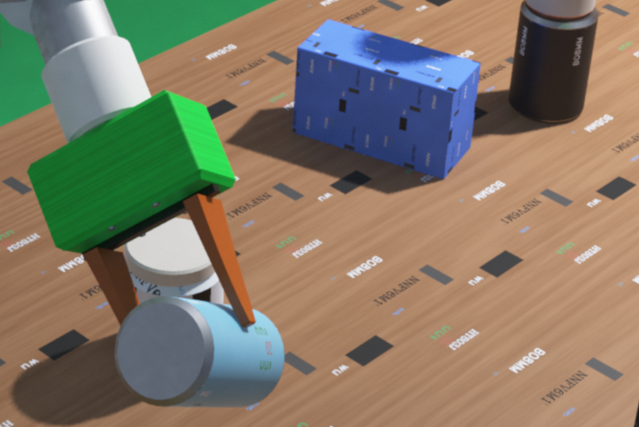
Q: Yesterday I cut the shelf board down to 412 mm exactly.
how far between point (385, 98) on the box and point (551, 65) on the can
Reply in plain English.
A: Measured point to point, point (385, 98) on the box and point (551, 65) on the can are 178 mm apart.
